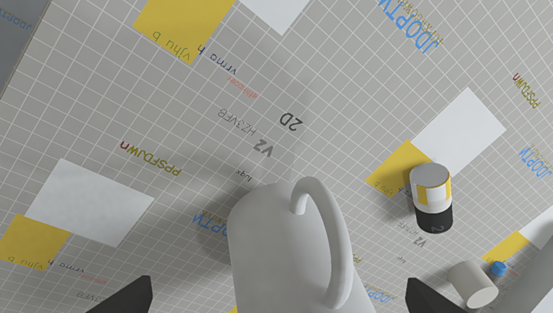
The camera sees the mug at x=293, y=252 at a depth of 0.195 m.
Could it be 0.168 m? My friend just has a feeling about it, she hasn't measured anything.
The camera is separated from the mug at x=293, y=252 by 0.195 m.
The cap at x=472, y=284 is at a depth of 0.325 m.
